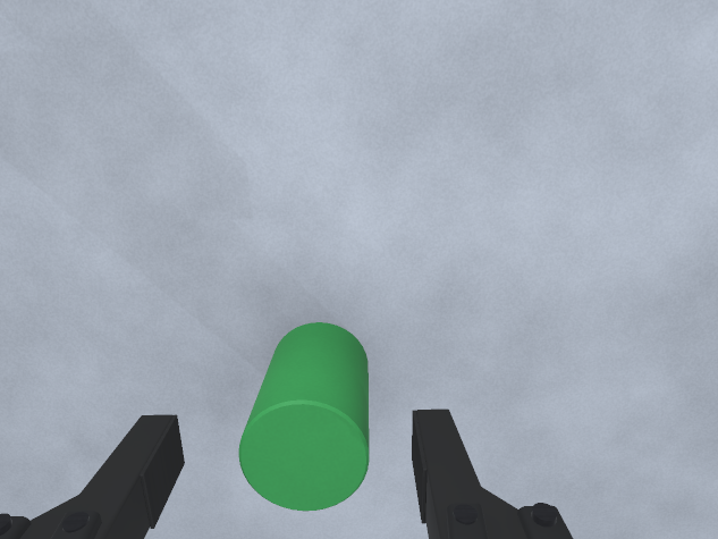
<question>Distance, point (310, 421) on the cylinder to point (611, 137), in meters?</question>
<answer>approx. 0.118 m</answer>
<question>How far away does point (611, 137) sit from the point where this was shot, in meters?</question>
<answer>approx. 0.149 m</answer>
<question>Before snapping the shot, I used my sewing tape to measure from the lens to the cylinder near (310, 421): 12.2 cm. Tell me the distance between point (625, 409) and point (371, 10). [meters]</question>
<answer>approx. 0.153 m</answer>
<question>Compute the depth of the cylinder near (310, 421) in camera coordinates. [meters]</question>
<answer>0.122 m</answer>
